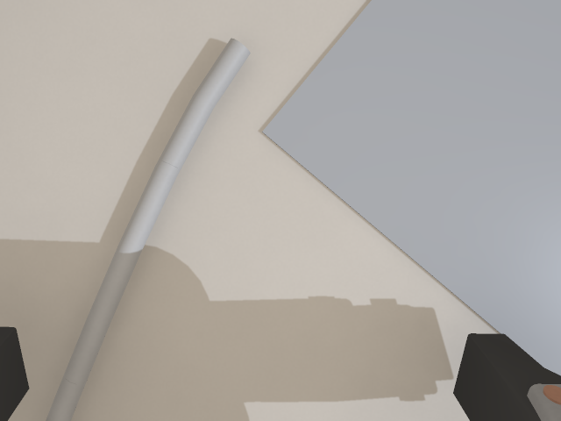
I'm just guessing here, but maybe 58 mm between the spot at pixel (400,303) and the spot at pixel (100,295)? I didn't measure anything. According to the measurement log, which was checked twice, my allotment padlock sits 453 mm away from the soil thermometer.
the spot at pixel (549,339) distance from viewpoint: 113 mm
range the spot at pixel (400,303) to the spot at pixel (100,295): 79 mm
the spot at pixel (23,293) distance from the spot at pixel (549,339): 143 mm
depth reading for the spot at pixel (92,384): 110 mm
